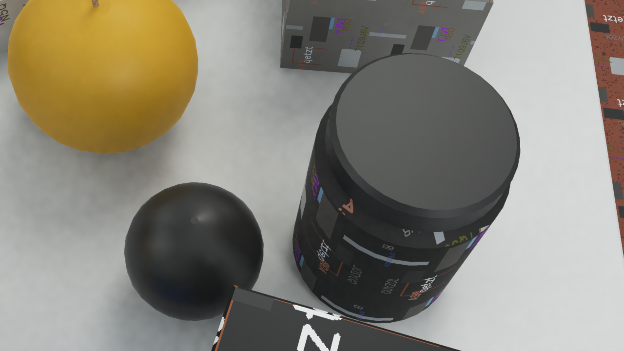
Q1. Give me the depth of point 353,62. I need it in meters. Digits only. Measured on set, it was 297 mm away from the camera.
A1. 0.297

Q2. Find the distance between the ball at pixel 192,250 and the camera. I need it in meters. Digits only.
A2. 0.218

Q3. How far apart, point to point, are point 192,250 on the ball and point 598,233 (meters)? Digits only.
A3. 0.149

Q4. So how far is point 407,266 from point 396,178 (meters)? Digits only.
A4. 0.03

